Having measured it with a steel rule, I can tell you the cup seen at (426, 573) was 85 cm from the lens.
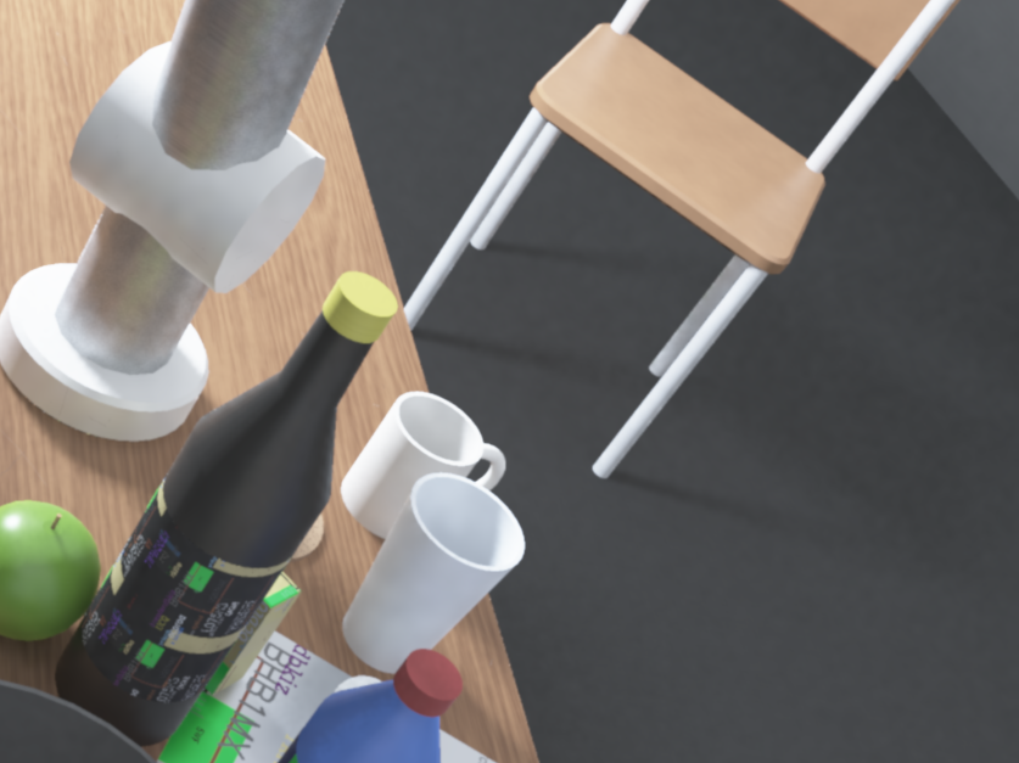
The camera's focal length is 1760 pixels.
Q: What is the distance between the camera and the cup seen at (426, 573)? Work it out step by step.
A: Depth ≈ 85.0 cm (your figure)
There's nothing to calculate: the depth is 85.0 cm.
